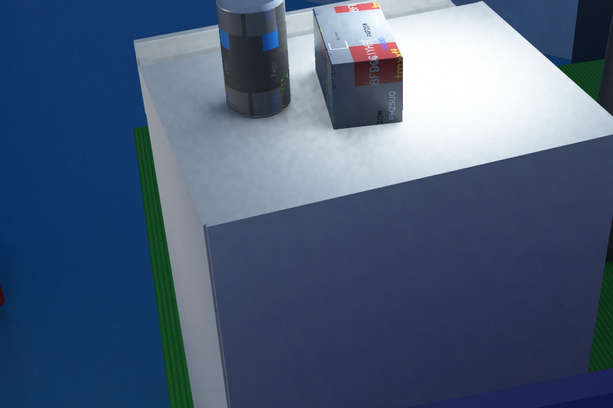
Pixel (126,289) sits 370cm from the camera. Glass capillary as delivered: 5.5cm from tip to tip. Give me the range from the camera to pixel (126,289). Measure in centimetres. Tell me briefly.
370 cm from the camera.
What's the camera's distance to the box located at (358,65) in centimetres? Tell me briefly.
133 cm.
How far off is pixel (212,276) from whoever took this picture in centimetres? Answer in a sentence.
The depth is 126.8 cm.
